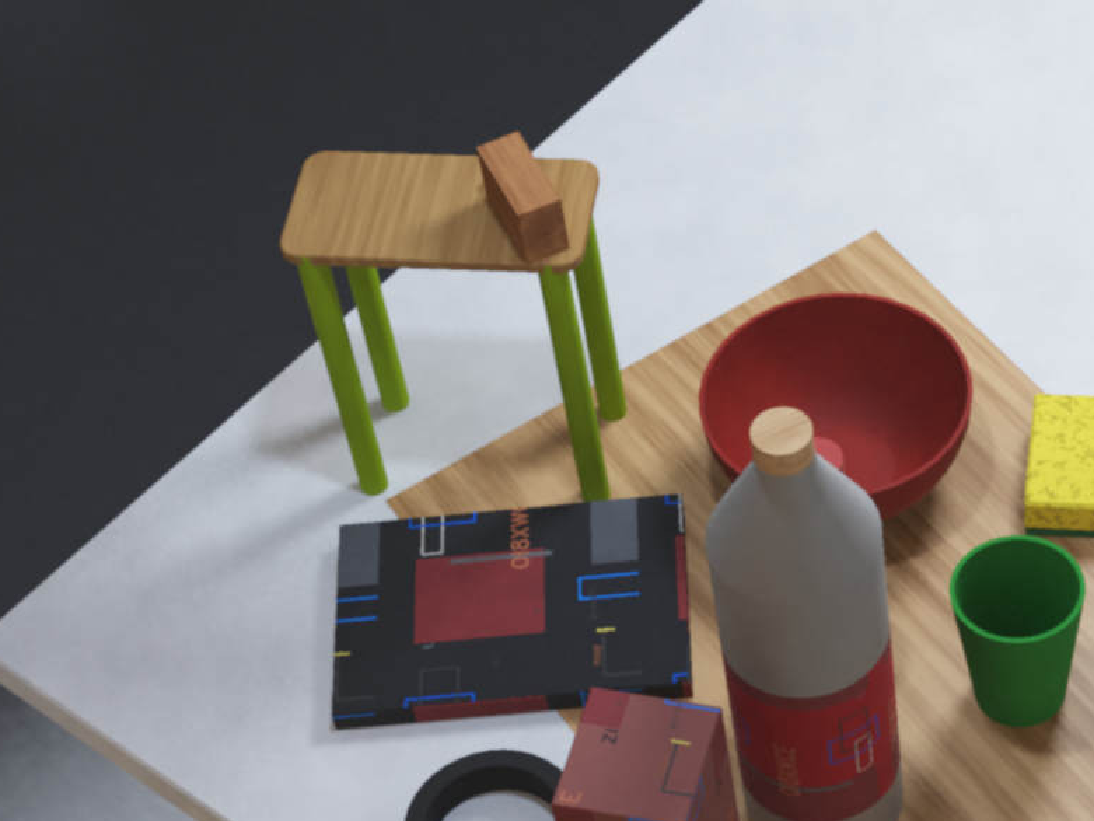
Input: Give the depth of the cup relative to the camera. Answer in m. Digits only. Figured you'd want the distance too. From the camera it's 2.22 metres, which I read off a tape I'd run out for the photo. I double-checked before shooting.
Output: 2.22
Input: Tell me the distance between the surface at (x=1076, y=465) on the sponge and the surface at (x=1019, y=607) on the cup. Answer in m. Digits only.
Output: 0.15
